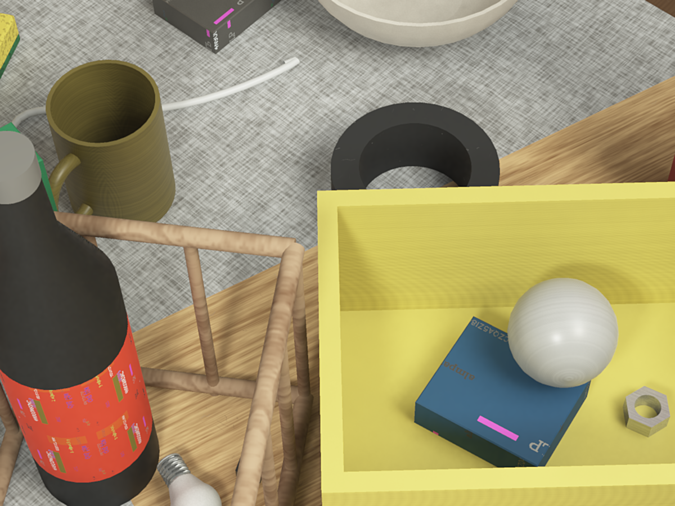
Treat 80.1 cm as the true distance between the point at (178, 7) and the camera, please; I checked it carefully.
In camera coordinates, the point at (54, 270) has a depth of 52.5 cm.
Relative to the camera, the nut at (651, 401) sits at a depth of 67 cm.
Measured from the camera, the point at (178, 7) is 80.1 cm away.
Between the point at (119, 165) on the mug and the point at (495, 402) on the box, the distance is 20.7 cm.
